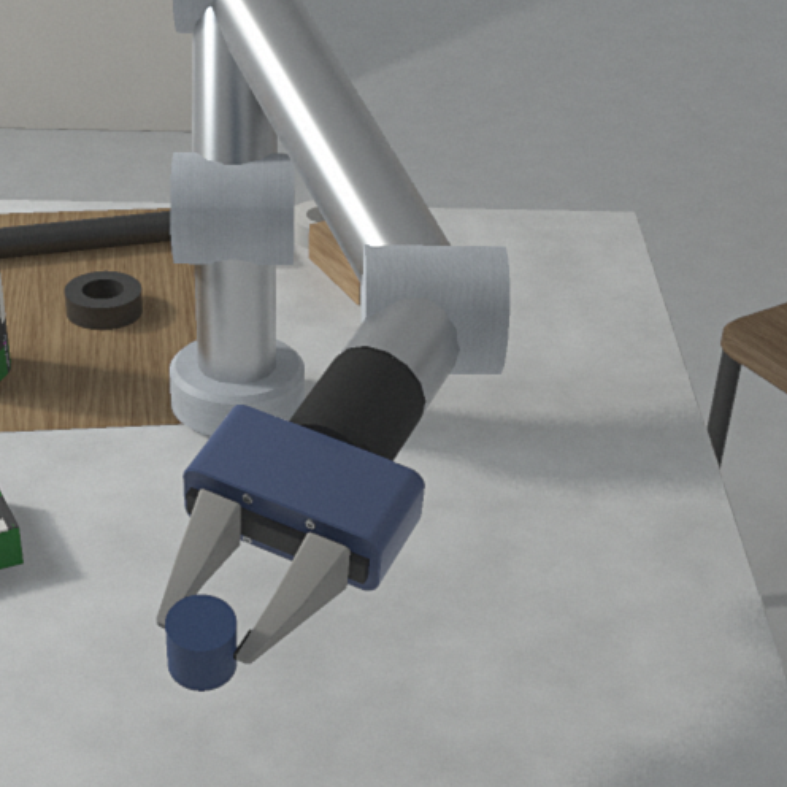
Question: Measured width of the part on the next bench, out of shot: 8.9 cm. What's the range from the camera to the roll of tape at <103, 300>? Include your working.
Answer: Real size ≈ 5.7 cm
Edges: (65, 300), (142, 300)
Size in pixels = 142 - 65 = 77 px
Focal length ≈ 1590 px
Distance from the camera = focal length × real size / size in pixels = 1590 × 5.7 / 77 = 117.7 cm
